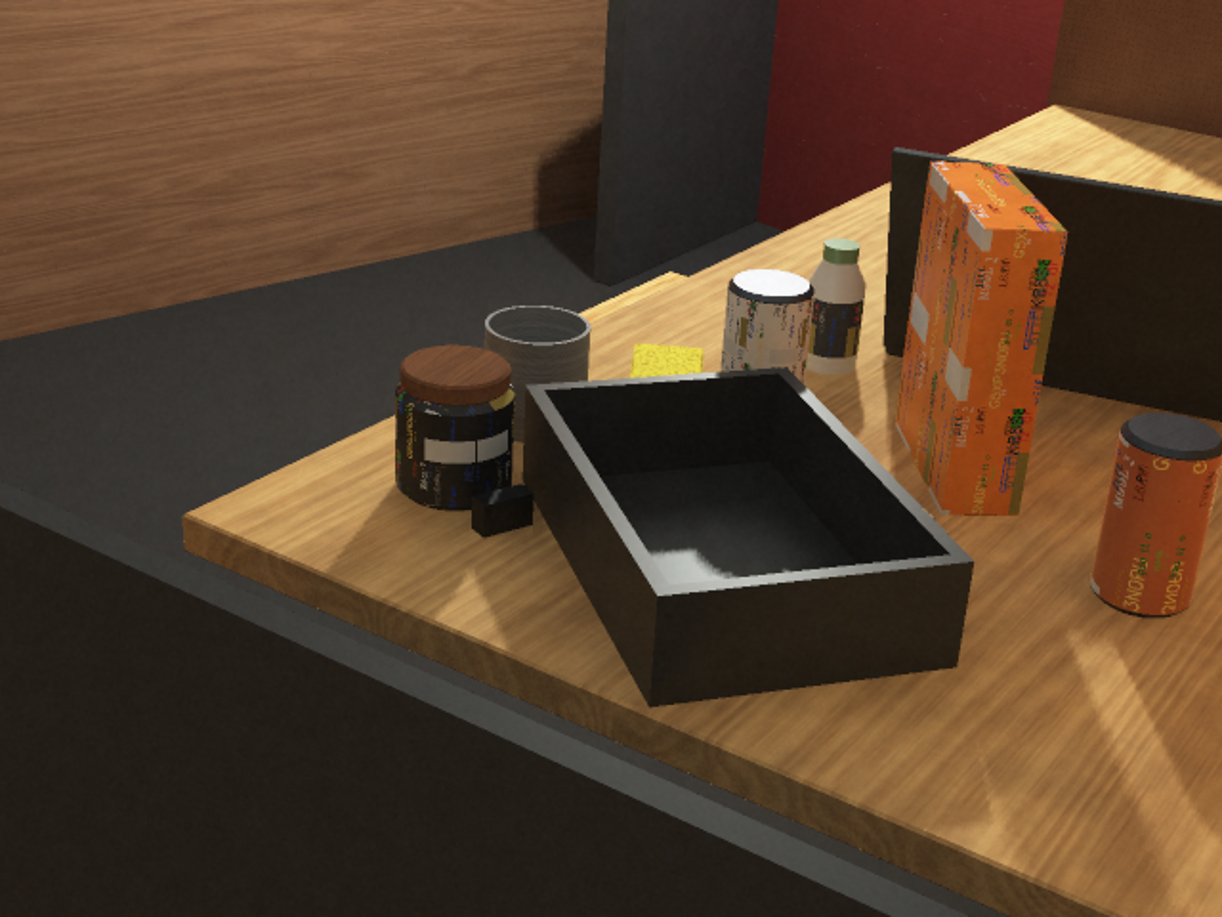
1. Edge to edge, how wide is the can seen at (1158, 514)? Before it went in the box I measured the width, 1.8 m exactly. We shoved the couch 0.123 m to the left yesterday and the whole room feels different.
I think there's been a mix-up: it looks like 0.065 m, not 1.8 m.
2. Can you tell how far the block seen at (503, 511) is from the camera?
around 1.195 m
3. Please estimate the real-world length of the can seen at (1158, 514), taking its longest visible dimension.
around 0.132 m
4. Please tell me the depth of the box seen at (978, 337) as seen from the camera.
around 1.209 m
